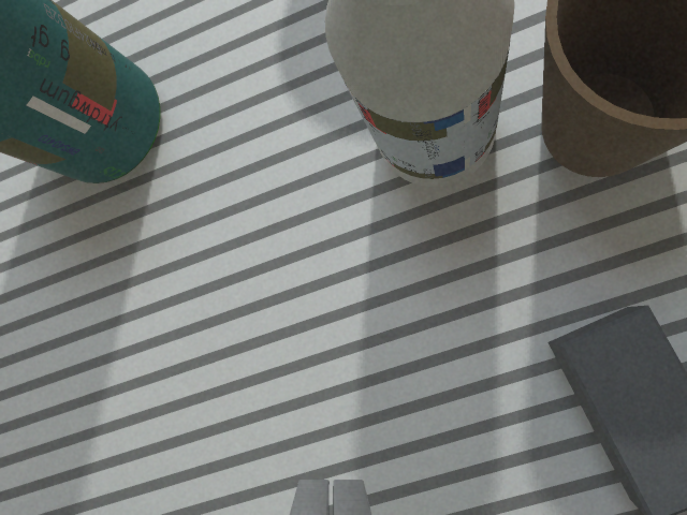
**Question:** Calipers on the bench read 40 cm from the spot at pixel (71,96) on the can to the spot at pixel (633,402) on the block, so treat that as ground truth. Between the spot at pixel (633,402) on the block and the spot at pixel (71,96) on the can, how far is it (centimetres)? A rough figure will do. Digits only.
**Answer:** 40

